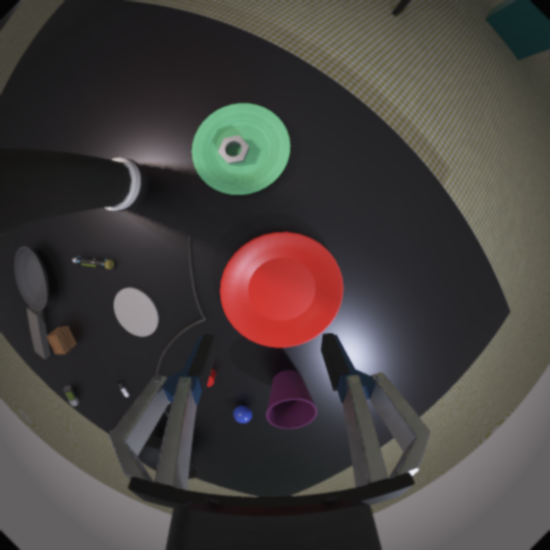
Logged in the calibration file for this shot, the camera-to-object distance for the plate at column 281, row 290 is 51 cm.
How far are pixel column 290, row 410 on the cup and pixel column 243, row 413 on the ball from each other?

About 14 cm

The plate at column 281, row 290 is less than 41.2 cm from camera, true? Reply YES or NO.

NO

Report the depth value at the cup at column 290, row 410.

About 54.5 cm

